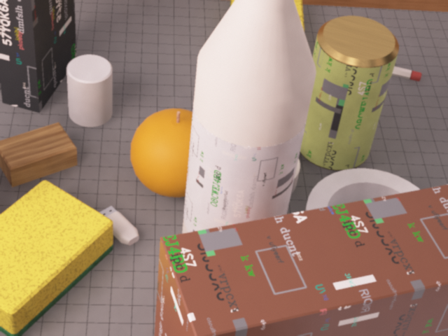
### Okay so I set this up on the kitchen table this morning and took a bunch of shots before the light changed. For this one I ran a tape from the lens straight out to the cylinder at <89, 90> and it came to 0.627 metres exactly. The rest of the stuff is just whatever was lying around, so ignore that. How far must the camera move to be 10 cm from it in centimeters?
52.7

